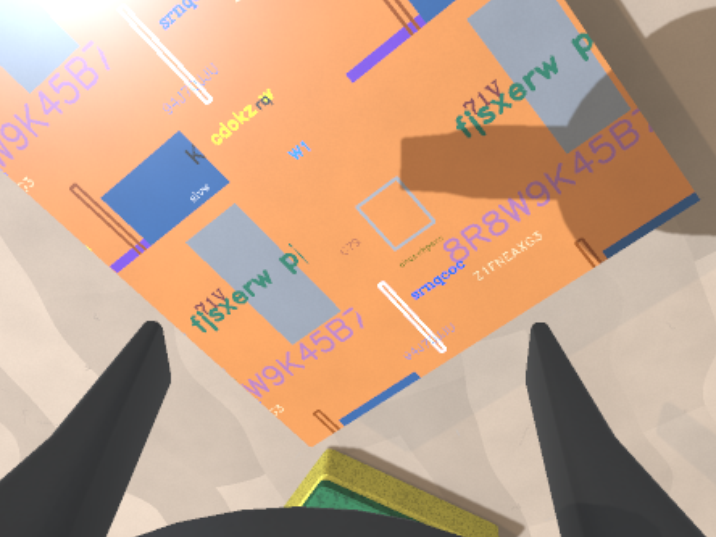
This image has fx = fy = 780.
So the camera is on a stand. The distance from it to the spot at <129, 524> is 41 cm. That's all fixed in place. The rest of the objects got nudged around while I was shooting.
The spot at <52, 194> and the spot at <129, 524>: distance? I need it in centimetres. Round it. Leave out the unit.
20

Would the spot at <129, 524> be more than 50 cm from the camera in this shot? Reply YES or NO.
NO

